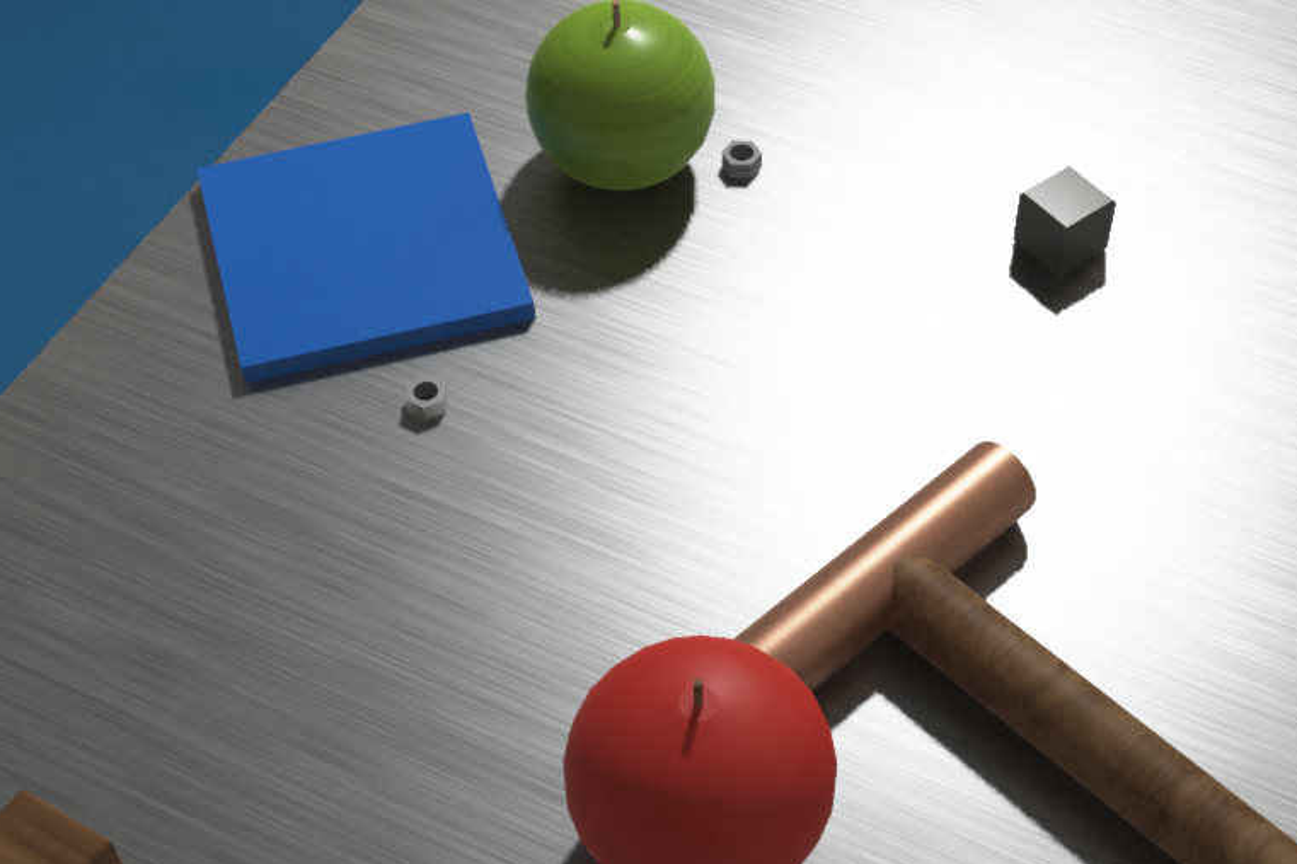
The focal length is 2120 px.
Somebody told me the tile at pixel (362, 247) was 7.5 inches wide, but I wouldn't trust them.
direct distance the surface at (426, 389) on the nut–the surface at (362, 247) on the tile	2.7 inches.
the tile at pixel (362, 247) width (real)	4 inches.
